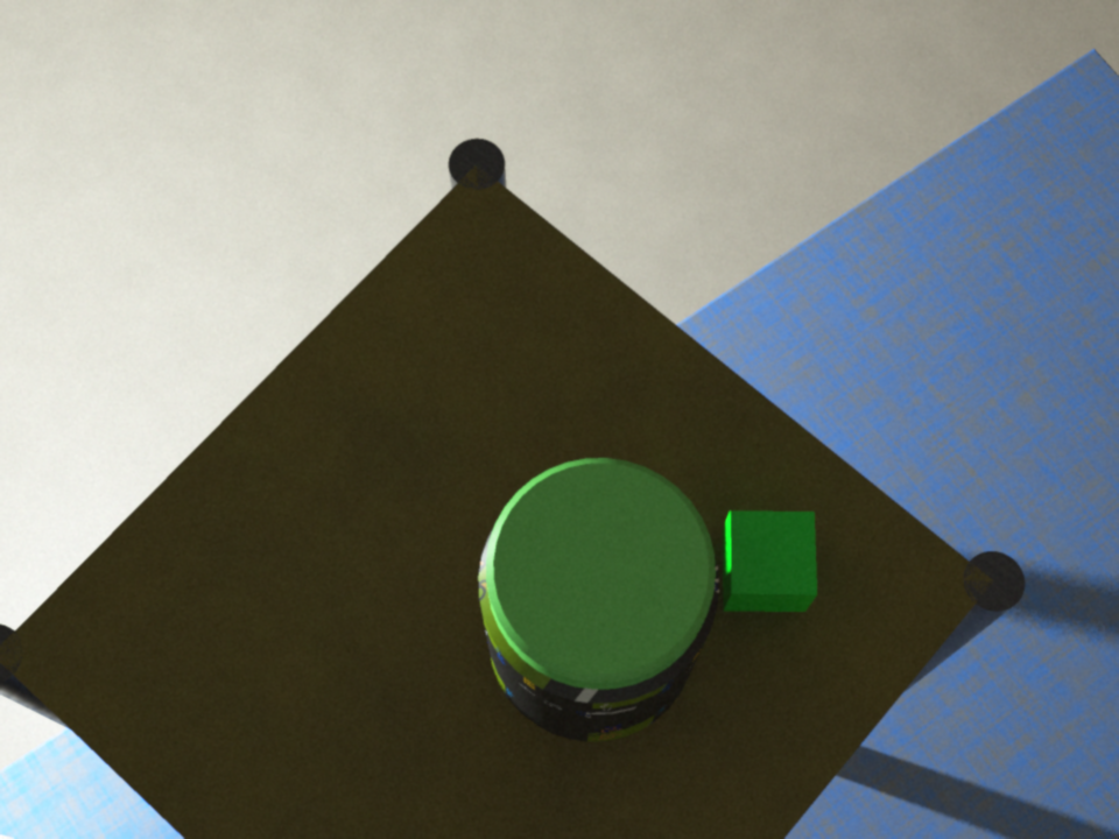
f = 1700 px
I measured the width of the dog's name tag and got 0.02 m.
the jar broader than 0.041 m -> Yes
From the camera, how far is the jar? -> ~0.443 m
